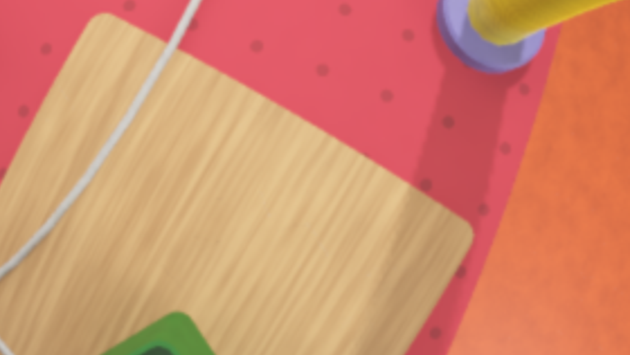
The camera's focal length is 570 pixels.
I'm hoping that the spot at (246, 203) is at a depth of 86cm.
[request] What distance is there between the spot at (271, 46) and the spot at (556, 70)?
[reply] roughly 123.5cm
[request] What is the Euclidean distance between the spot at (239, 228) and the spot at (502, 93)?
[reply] Roughly 23.9cm.
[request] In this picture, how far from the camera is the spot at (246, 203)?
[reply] About 42.5cm from the camera.
